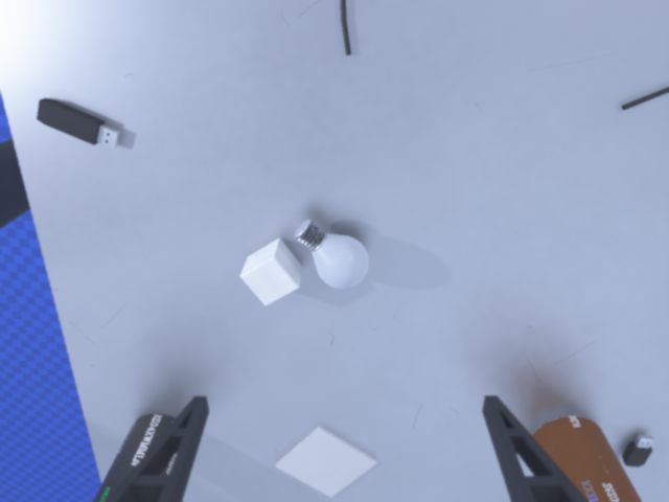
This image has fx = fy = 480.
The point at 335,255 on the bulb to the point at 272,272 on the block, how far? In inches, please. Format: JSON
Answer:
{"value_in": 1.9}
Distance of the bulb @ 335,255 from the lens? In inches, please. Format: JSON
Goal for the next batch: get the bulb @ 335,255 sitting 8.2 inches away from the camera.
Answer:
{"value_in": 12.9}
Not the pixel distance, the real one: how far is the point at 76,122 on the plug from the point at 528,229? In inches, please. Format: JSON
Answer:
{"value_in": 12.7}
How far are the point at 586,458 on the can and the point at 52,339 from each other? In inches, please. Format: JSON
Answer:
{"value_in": 53.8}
